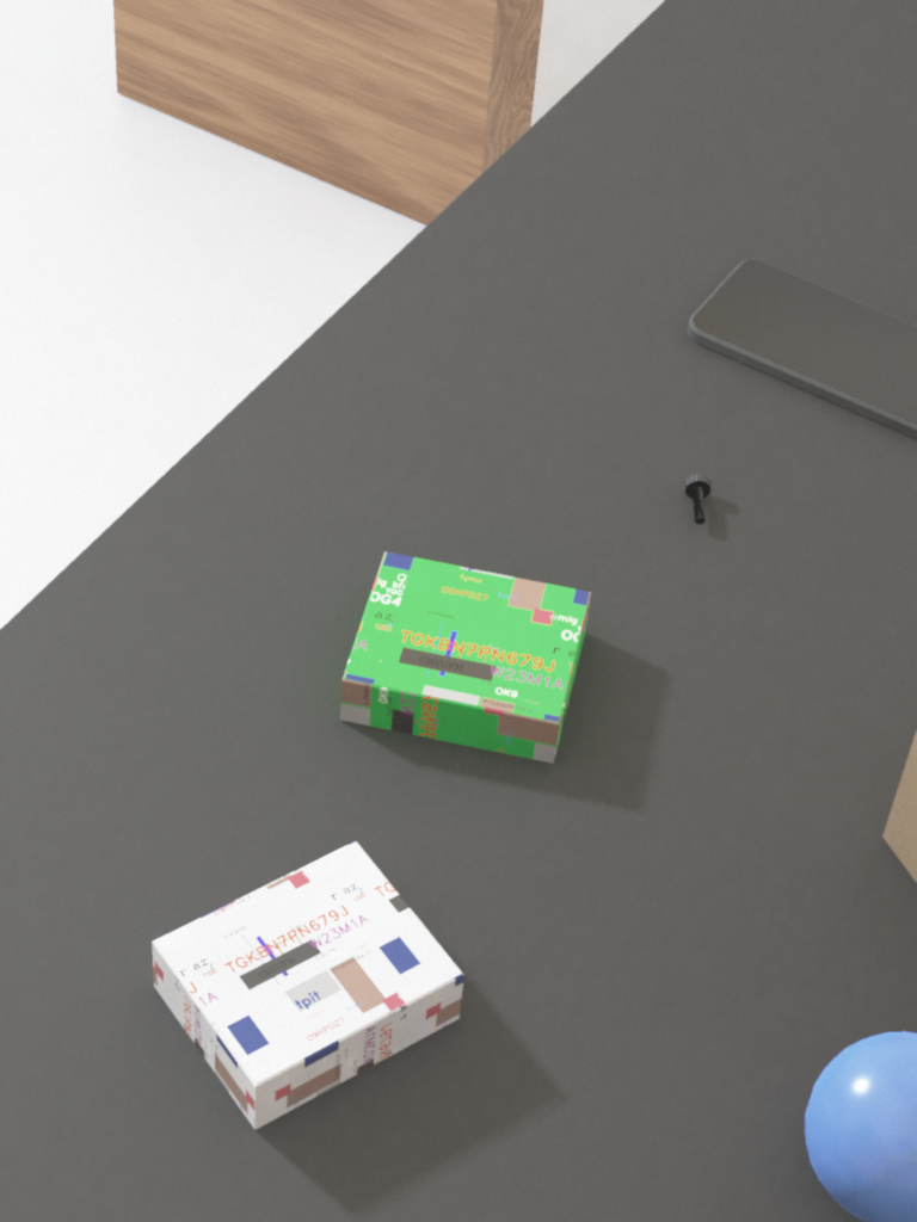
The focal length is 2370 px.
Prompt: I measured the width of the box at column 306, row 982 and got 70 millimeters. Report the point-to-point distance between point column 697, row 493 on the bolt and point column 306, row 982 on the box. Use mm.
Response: Approx. 252 millimeters

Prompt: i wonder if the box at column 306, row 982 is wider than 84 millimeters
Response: No

